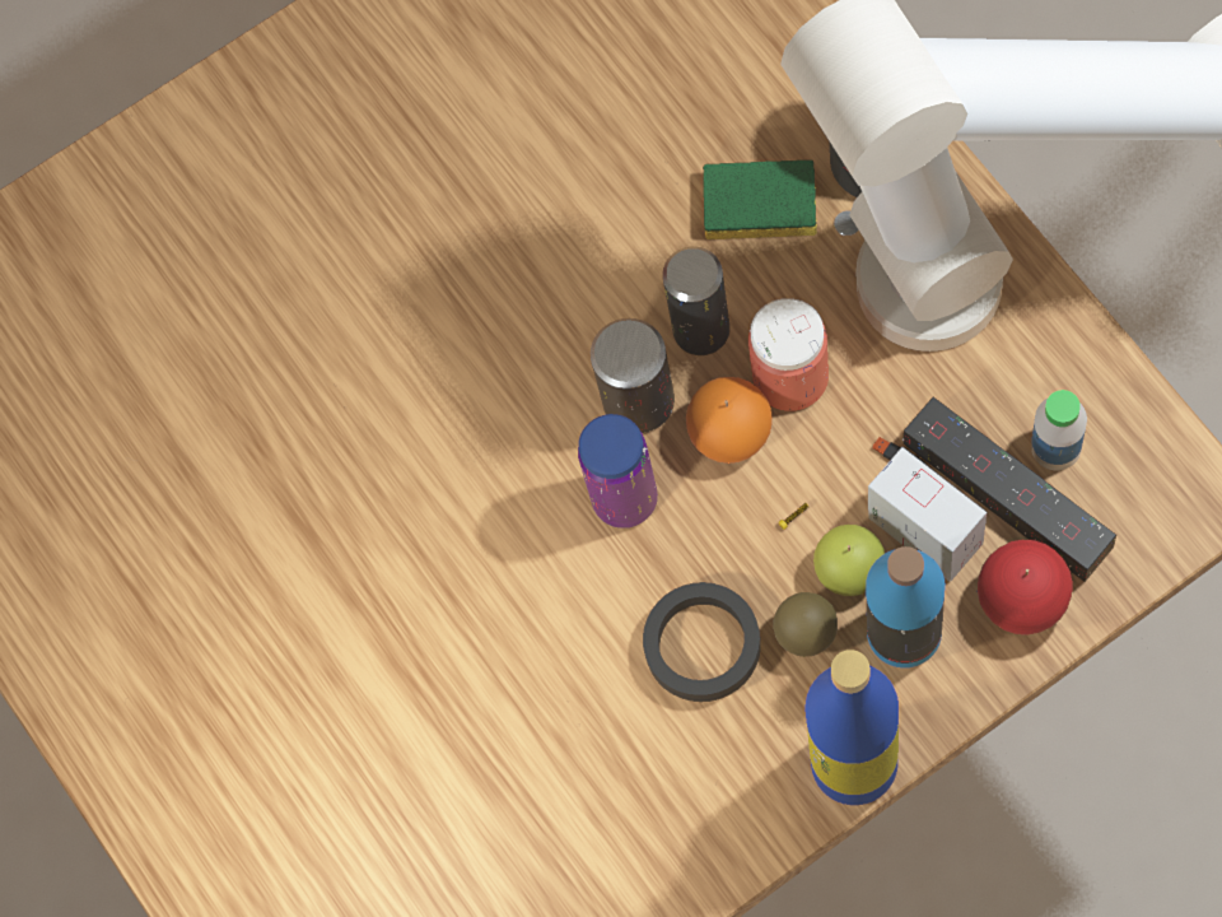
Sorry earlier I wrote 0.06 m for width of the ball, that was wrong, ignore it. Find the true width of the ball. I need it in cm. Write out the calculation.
Distance from the camera ≈ 243.7 cm
Edge pixels: (774, 624), (836, 624)
Size in pixels = 836 - 774 = 62 px
Focal length ≈ 2800 px
Real size = distance from the camera · size in pixels / focal length = 243.7 · 62 / 2800 = 5.4 cm
